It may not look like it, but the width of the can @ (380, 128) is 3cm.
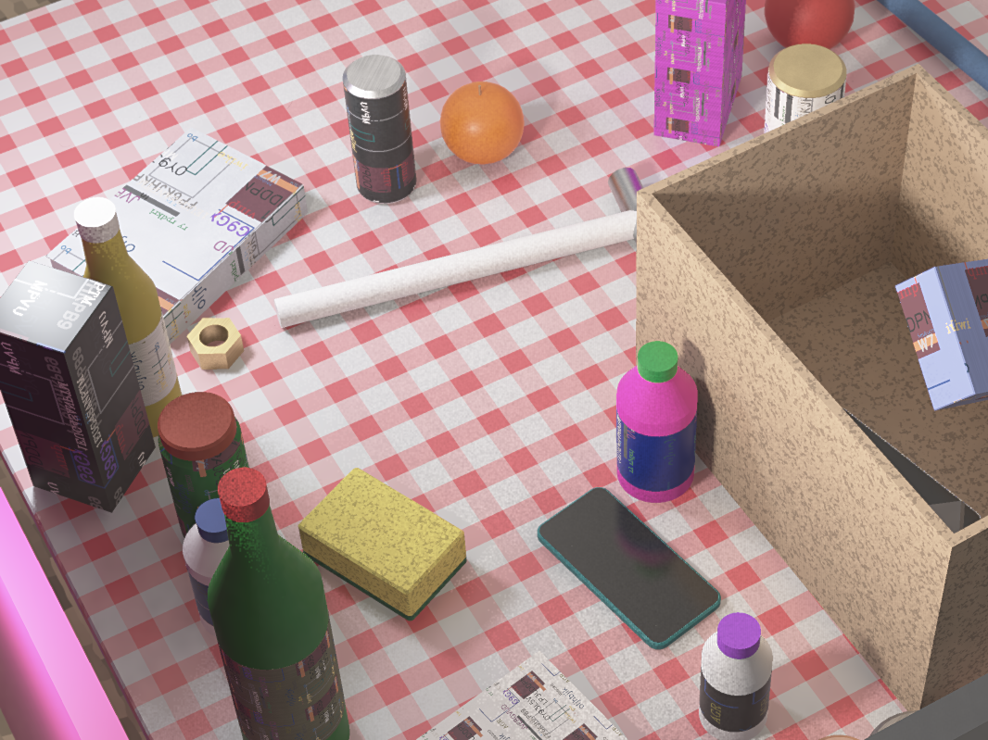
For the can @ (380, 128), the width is 3cm.
